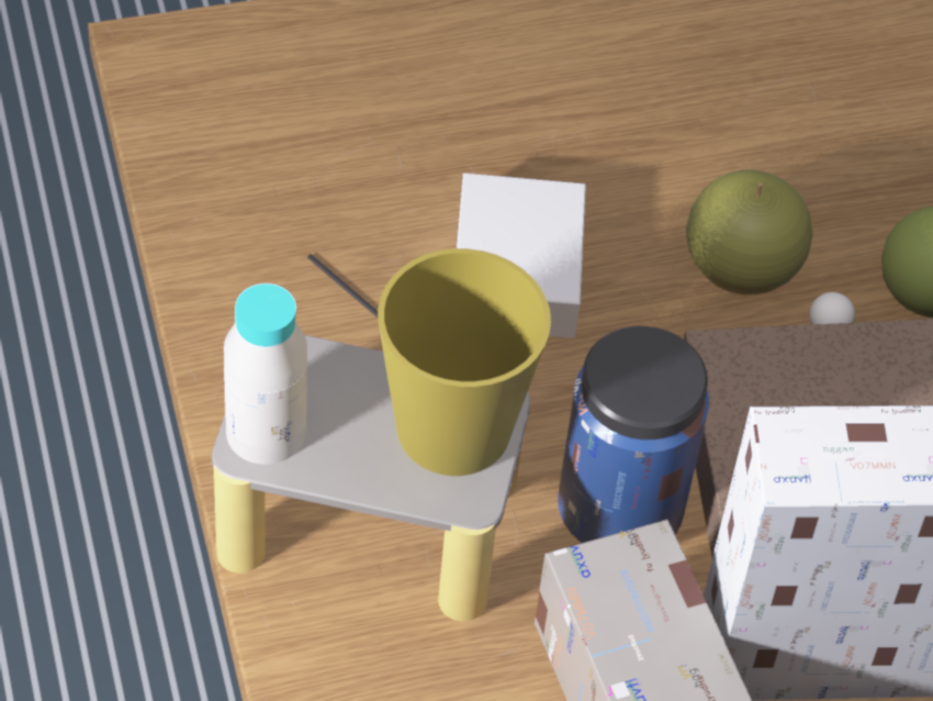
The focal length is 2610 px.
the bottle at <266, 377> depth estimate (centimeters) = 132
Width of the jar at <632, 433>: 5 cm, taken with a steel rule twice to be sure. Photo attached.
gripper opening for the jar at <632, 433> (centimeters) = 5
